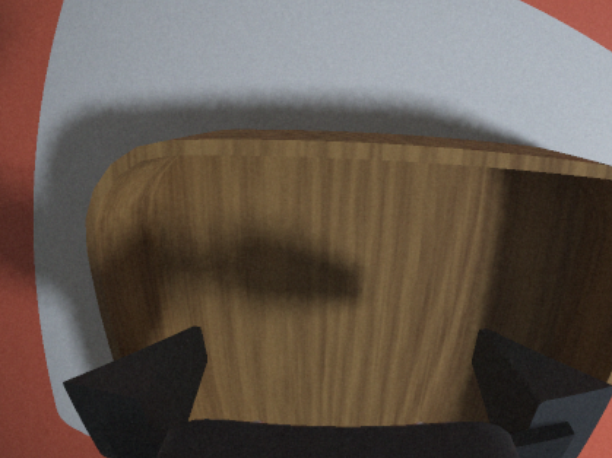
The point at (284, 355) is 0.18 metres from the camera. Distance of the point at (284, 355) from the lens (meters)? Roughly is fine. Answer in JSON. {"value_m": 0.18}
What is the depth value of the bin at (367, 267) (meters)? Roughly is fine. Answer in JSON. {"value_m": 0.16}
